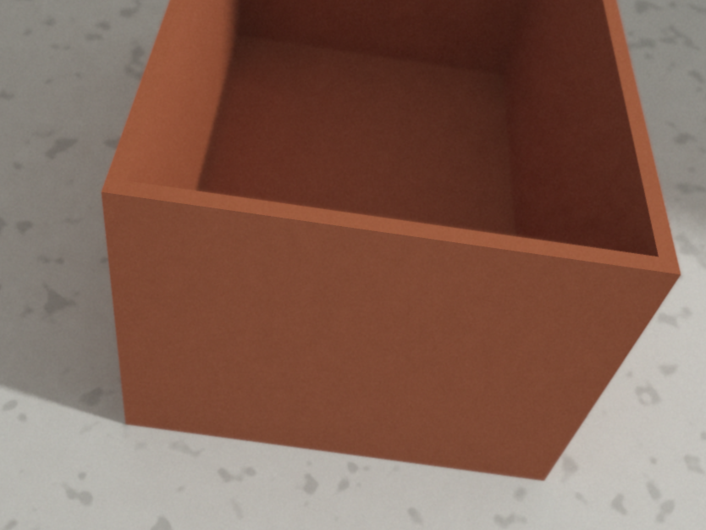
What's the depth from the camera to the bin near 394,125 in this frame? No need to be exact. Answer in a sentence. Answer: It's roughly 29 cm from the lens.
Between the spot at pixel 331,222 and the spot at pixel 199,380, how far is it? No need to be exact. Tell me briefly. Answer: Close to 6 cm.
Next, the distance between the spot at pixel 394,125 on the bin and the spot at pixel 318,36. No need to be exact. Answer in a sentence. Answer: I get 5 cm.
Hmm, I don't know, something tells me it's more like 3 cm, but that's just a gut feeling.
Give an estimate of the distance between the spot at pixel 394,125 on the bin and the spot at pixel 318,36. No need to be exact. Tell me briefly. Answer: Approximately 5 cm.
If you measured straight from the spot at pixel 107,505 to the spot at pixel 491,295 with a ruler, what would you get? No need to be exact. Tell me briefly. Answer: Close to 10 cm.
